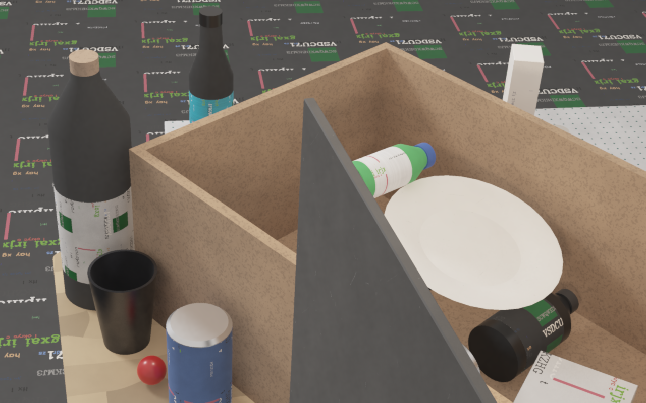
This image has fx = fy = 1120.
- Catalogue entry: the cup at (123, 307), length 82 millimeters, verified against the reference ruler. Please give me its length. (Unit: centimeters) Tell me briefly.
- The true length of the cup at (123, 307), not its pixel size, is 8.2 centimetres.
